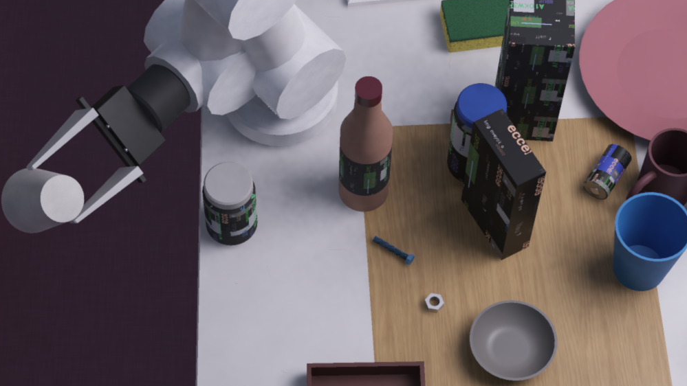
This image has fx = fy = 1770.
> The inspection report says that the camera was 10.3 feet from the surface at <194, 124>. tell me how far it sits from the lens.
10.3 feet
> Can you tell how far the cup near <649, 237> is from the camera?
about 6.9 feet
